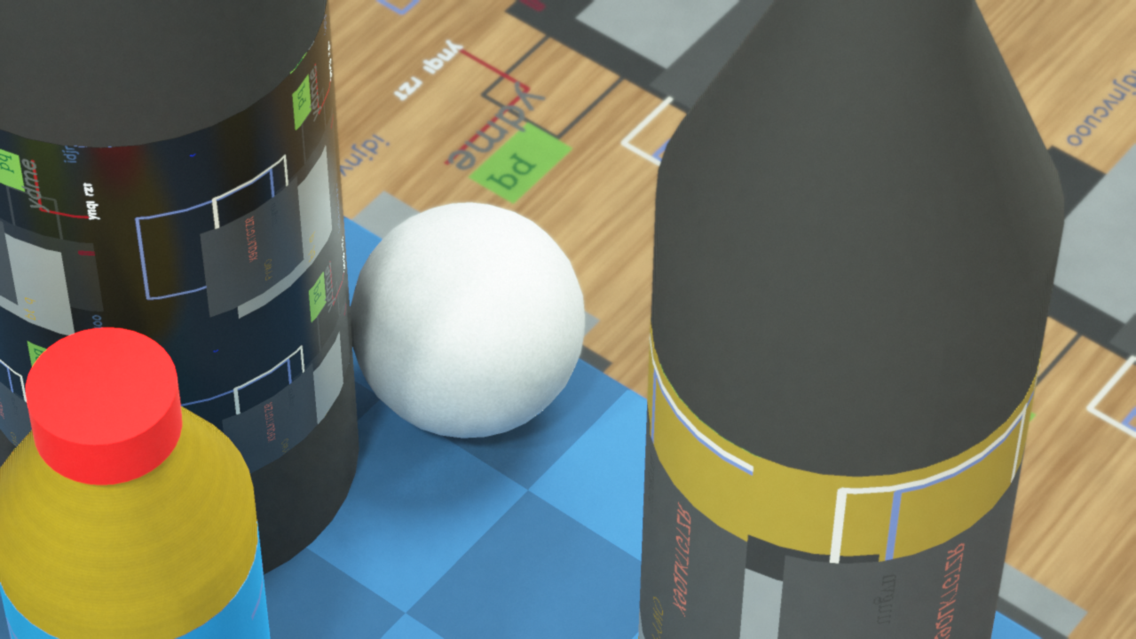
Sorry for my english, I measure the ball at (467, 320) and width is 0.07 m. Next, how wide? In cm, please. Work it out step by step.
Real span ≈ 7.0 cm (your figure)
No estimate is needed, so the answer is 7.0 cm.
